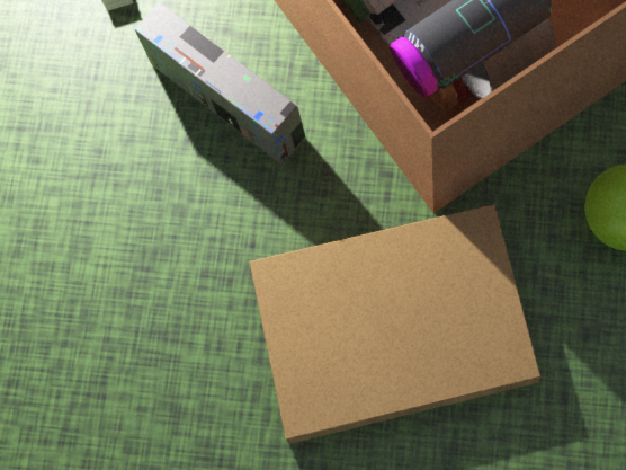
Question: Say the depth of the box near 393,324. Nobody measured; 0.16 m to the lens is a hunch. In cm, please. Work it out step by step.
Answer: Actual size: about 24.2 cm
Edges: (268, 353), (517, 291)
Size in pixels = sqrt((517 - 268)^2 + (353 - 291)^2) = 257 px
Focal length: about 1470 px
Distance = focal length * actual size / size in pixels = 1470 * 24.2 / 257 = 138.4 cm
